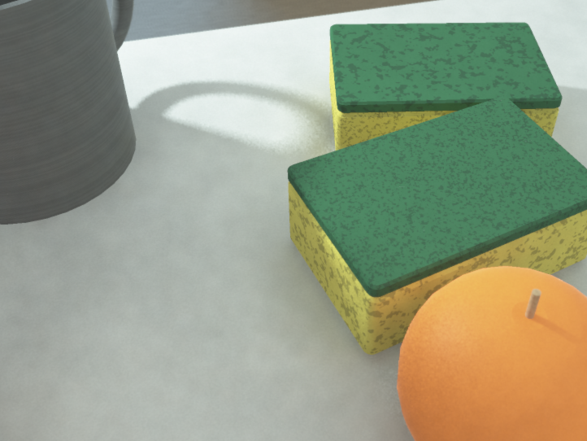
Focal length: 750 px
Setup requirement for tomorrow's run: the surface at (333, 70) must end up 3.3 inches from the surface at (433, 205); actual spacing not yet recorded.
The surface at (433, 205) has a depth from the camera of 10.7 inches.
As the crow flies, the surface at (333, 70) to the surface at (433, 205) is 4 inches.
